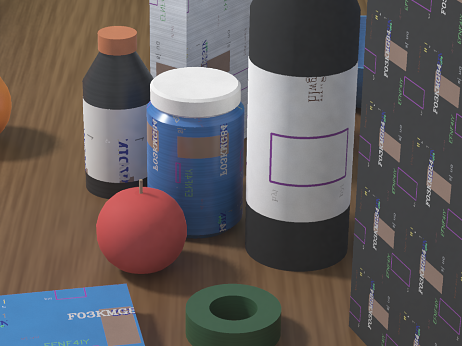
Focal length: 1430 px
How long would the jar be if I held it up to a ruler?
128 mm
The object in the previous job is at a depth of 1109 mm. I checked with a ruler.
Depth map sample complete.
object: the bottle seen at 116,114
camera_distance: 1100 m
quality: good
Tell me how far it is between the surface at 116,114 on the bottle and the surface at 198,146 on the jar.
94 mm
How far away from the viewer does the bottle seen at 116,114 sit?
It looks closer to 1095 mm, so I'd double-check that 1100 m.
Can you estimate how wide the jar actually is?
71 mm
